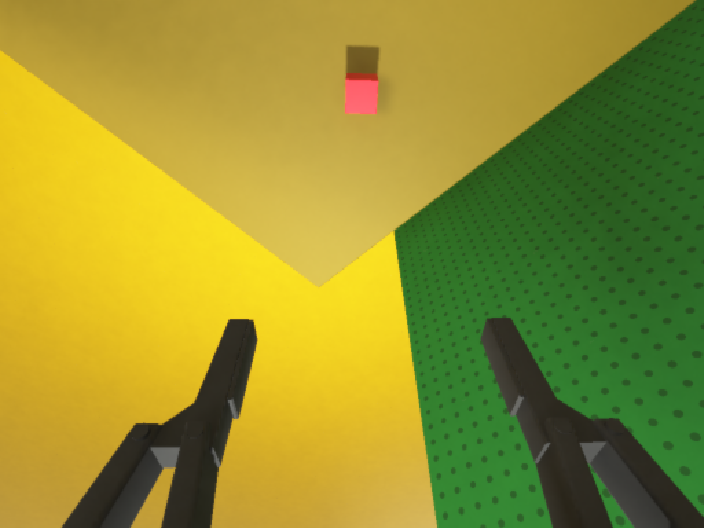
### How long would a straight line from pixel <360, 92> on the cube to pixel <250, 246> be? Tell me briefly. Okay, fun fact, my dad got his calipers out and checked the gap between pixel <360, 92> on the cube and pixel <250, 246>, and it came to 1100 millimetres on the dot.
Between pixel <360, 92> on the cube and pixel <250, 246>, the distance is 1100 millimetres.

